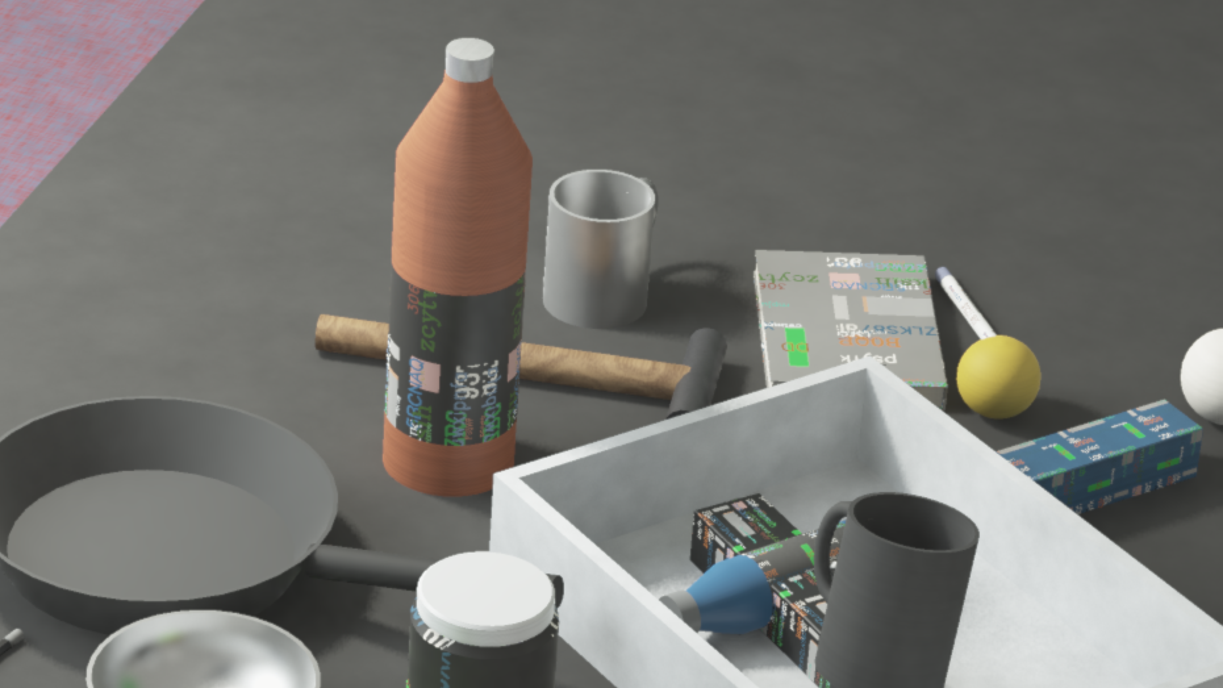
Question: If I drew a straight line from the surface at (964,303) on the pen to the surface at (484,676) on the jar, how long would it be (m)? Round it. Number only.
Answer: 0.7

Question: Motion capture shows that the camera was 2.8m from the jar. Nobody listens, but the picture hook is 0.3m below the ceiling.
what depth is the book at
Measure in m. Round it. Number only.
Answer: 3.3

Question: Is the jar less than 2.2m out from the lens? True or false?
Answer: false

